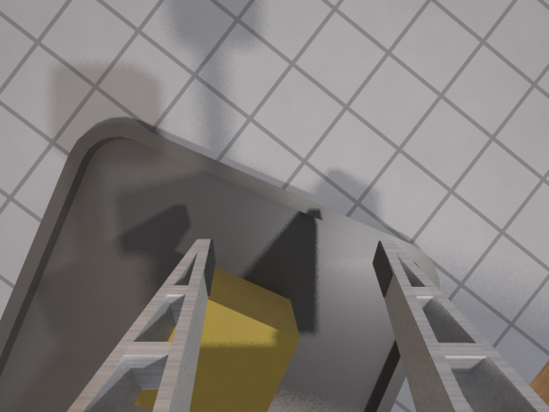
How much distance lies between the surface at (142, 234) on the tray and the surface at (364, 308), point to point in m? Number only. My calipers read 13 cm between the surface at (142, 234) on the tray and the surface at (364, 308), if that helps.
0.13
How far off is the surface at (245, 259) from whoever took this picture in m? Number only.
0.184
